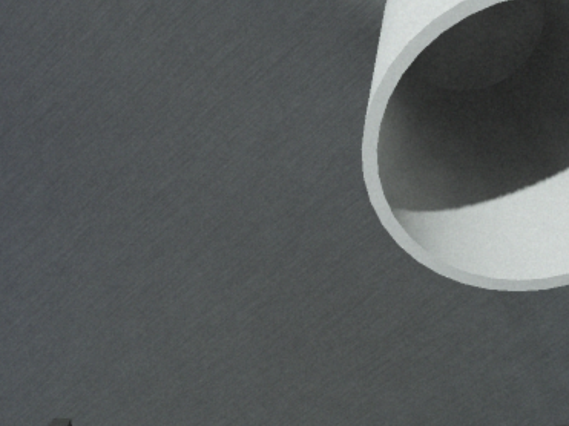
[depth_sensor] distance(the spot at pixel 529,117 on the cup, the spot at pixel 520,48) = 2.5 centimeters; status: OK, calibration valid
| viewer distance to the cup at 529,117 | 20.8 centimeters |
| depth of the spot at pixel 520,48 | 22.2 centimeters |
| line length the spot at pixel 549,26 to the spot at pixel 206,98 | 10 centimeters |
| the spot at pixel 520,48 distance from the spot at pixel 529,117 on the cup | 2.5 centimeters |
